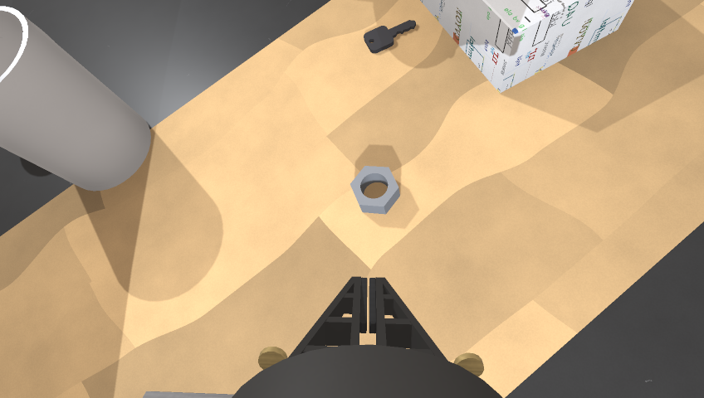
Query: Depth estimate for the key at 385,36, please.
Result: around 11.7 inches
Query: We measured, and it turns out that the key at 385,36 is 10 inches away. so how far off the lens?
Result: 10 inches
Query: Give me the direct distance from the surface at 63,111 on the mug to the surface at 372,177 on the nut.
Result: around 6.1 inches
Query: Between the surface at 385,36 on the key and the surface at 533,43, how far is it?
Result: around 3.5 inches
